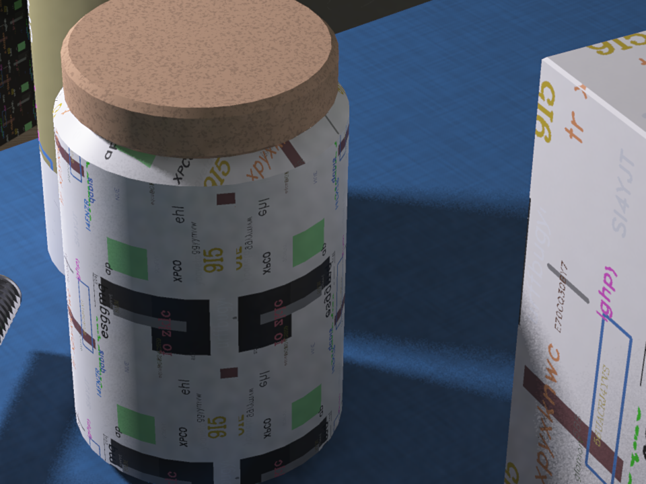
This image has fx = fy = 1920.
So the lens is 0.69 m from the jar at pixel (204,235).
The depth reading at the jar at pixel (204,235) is 0.69 m.
